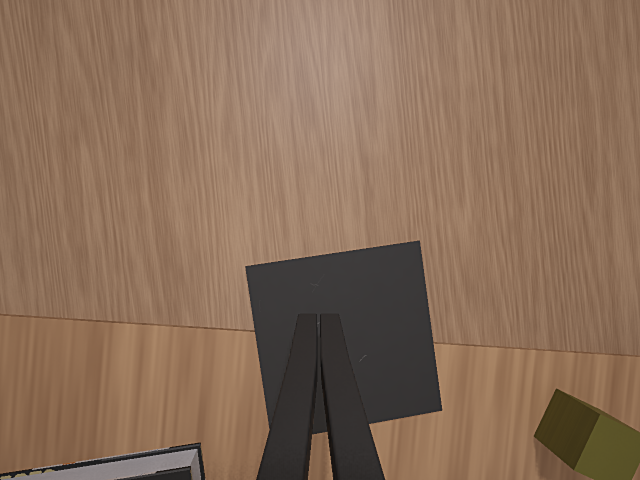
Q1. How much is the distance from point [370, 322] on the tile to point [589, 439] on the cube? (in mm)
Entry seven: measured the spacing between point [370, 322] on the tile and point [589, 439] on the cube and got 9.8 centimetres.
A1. 98 millimeters

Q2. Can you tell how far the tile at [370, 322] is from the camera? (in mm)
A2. approx. 165 millimeters

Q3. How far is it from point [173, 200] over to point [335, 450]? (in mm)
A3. approx. 119 millimeters

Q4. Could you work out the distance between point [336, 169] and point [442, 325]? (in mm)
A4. approx. 87 millimeters

